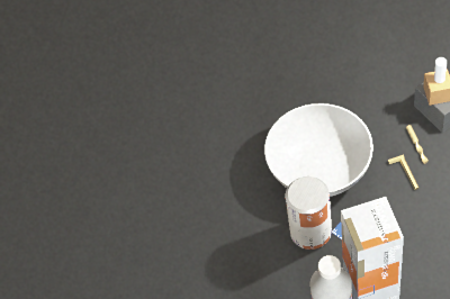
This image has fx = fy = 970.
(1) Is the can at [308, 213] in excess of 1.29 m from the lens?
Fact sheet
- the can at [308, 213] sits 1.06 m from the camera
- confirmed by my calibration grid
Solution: no
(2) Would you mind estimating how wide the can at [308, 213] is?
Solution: 0.05 m
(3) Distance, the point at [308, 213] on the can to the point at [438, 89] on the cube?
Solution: 0.24 m
